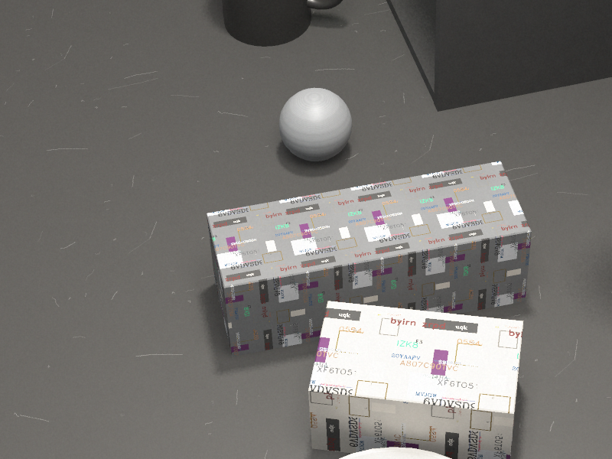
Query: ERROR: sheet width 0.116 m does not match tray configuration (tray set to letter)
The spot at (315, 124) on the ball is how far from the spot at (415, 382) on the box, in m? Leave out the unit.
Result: 0.27
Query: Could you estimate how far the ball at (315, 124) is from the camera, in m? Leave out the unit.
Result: 1.173
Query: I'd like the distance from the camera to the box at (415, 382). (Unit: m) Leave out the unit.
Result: 0.978
